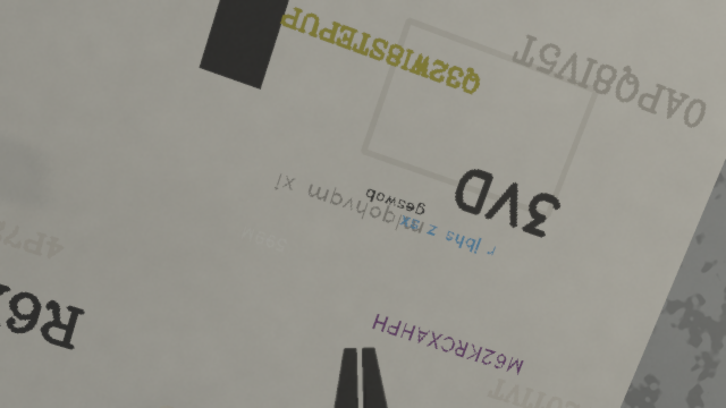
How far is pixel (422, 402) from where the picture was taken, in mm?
approximately 146 mm
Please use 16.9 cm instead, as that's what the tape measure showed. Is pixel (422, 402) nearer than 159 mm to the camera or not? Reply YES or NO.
NO
